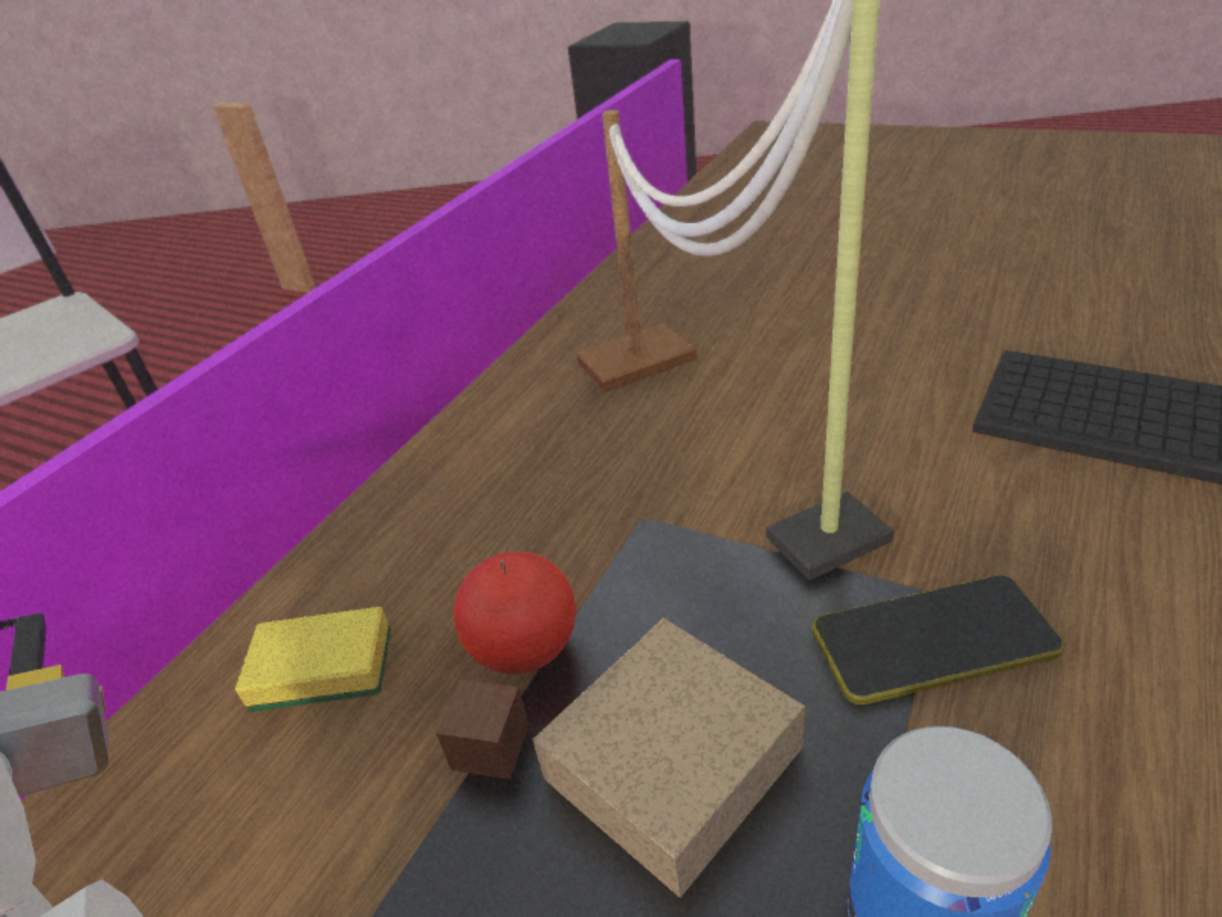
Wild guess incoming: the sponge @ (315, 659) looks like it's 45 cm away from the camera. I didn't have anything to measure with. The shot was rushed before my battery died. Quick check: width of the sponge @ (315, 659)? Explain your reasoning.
Depth ~ 58.5 cm
Endpoints: (307, 616), (318, 701)
Apparent size = sqrt((318 - 307)**2 + (701 - 616)**2) = 86 px
Focal length ~ 830 px
Physical size = depth * apparent size / focal length = 58.5 * 86 / 830 = 6.1 cm
